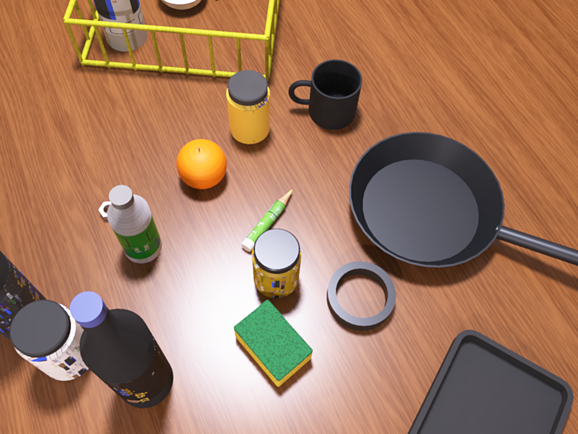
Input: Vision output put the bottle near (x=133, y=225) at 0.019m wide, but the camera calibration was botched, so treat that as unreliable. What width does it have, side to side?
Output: 0.056m.
